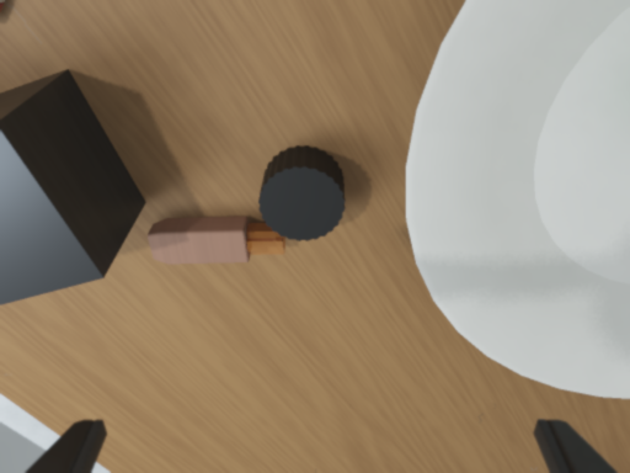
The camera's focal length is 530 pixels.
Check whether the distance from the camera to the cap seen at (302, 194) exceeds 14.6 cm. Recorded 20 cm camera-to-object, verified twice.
yes
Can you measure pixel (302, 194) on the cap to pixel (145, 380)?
roughly 15.7 cm
